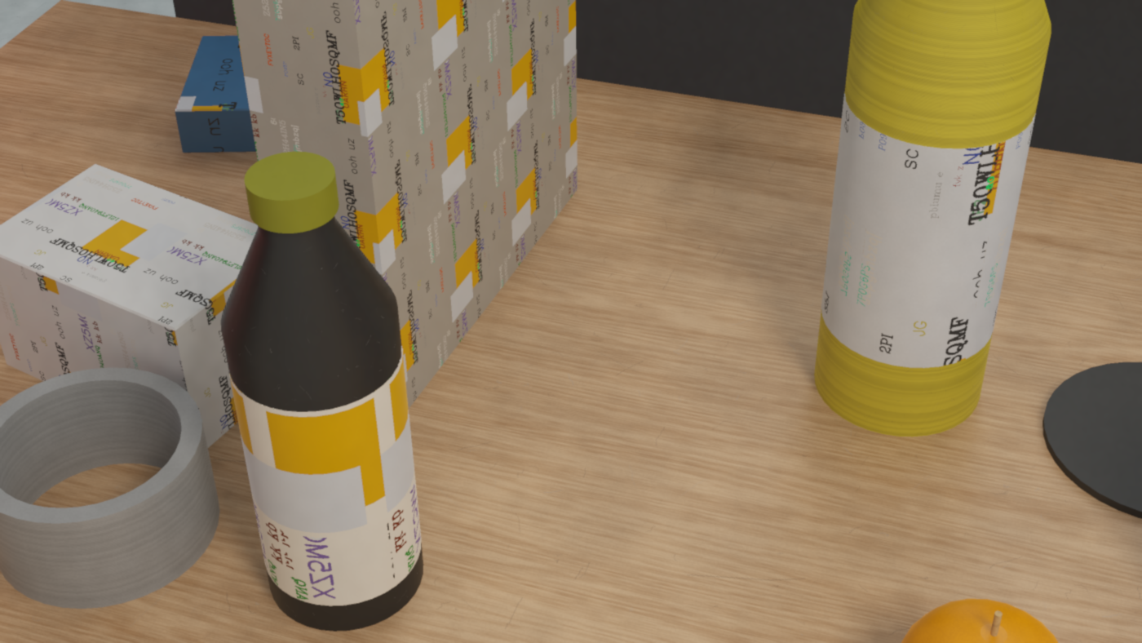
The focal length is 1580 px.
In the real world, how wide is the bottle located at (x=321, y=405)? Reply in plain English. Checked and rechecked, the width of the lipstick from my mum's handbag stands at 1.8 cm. Probably around 6.1 cm.
